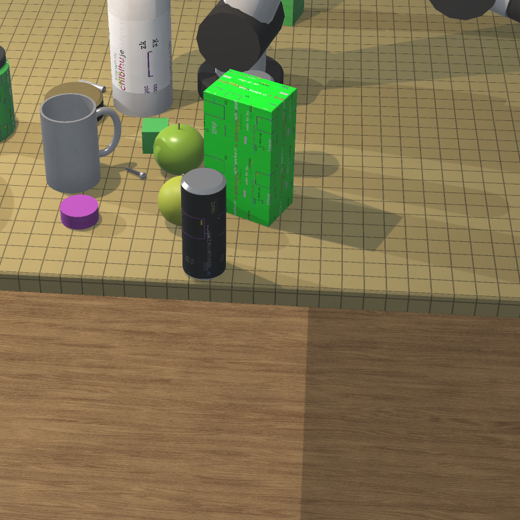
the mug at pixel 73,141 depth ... 1.69 meters.
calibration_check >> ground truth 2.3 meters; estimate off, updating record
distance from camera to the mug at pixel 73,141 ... 2.3 meters.
